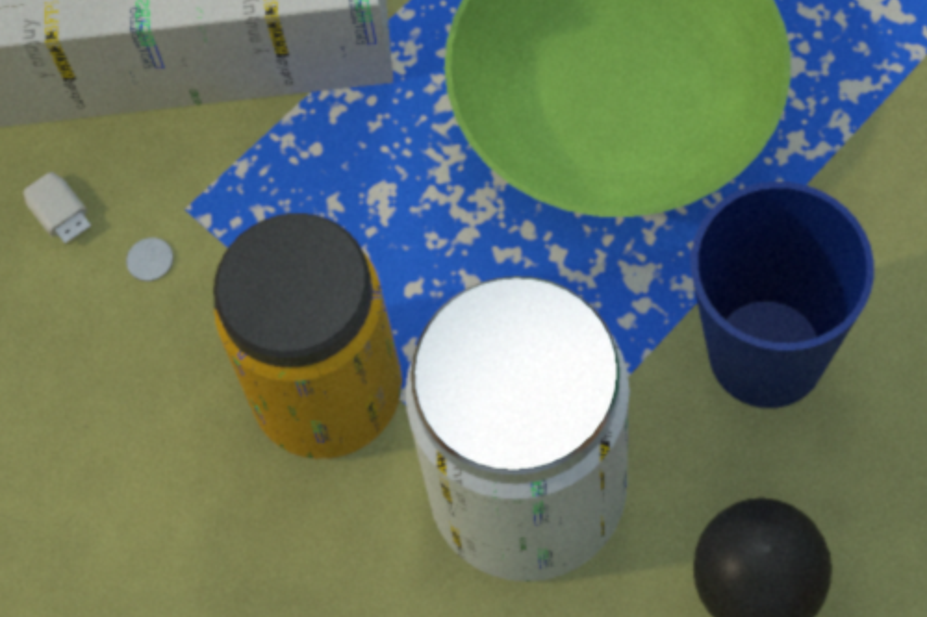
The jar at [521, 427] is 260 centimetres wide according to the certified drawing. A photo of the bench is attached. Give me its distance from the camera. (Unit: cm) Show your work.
260 centimetres can't be right, so I'll go by the picture.
True size: about 8.1 cm
Opposite edges: (412, 428), (627, 428)
Size in the image = 627 - 412 = 215 px
Focal length: about 2100 px
Distance = focal length * true size / size in the image = 2100 * 8.1 / 215 = 79.1 cm
